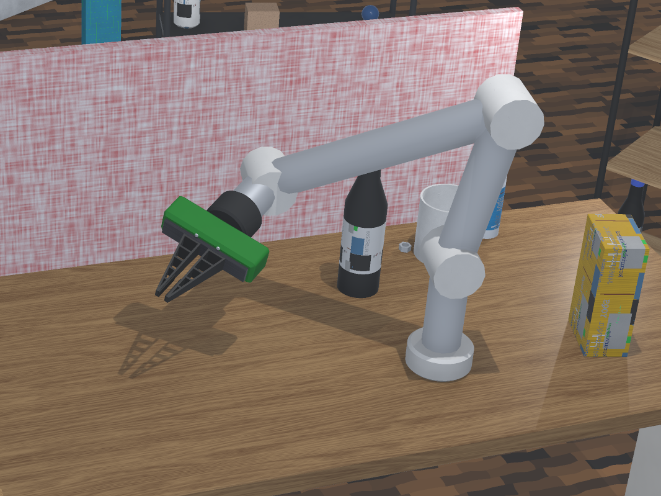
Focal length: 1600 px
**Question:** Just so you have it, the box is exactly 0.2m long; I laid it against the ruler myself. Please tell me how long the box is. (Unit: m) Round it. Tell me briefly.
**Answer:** 0.2m.

